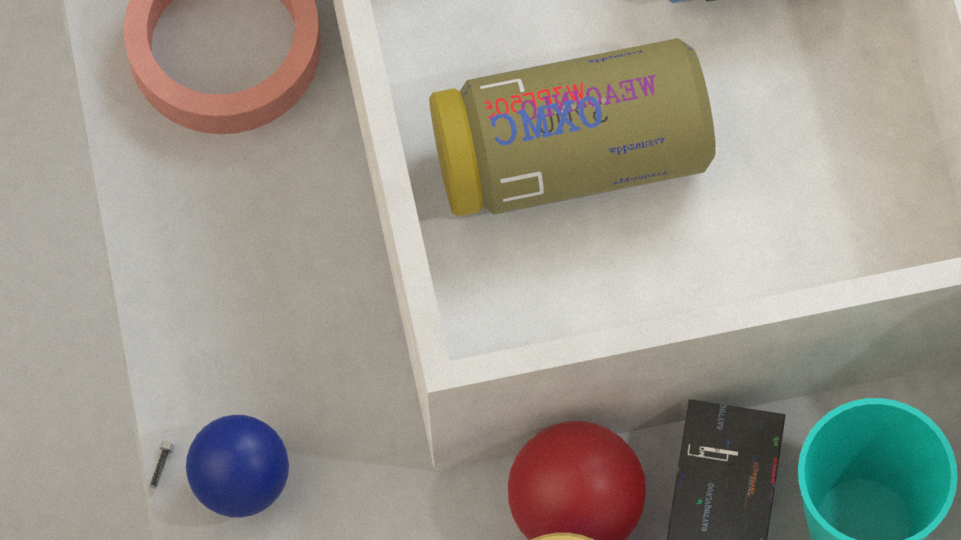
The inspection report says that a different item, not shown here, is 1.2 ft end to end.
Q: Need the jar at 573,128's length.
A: approximately 0.4 ft
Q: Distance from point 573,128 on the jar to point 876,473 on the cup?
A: approximately 0.7 ft
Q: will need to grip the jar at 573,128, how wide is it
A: approximately 0.2 ft
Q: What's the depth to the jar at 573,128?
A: approximately 5.7 ft
